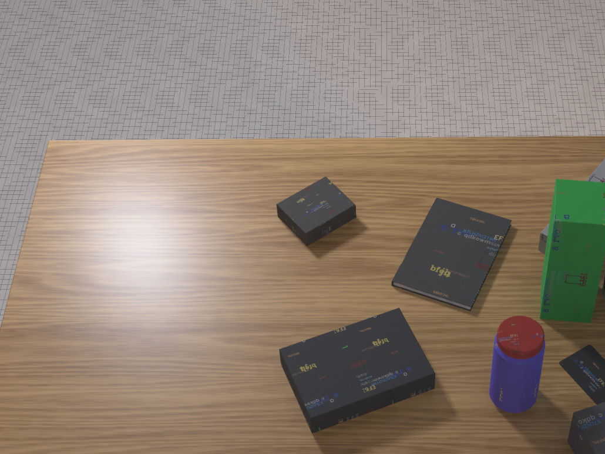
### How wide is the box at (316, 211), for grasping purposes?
0.09 metres wide.

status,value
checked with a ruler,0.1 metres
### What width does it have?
Using the given value, 0.1 metres.

